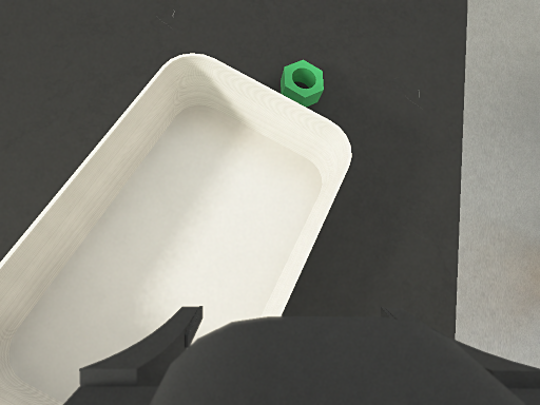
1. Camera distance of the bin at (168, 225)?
Maybe 10.1 in.
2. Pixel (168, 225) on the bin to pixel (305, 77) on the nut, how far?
7.9 in
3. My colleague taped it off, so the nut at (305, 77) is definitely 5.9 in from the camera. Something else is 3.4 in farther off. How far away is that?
That would be 9.3 in.
